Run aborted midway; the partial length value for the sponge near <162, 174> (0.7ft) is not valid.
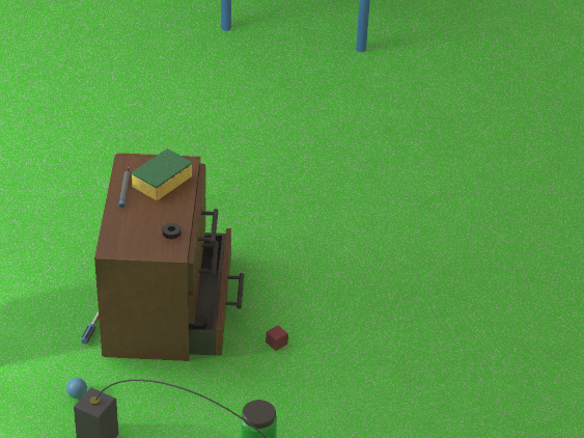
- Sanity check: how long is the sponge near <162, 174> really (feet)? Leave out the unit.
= 0.4
